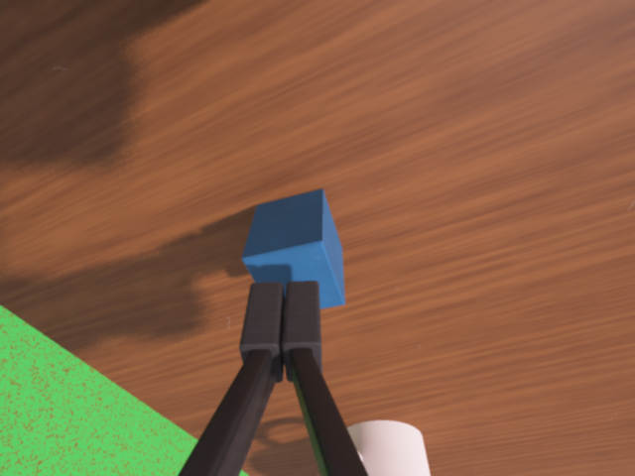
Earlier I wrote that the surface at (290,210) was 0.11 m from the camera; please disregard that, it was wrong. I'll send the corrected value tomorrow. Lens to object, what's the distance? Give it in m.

0.137 m

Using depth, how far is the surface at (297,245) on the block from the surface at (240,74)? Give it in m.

0.061 m

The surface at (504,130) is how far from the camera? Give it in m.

0.128 m

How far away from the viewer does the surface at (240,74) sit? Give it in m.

0.119 m

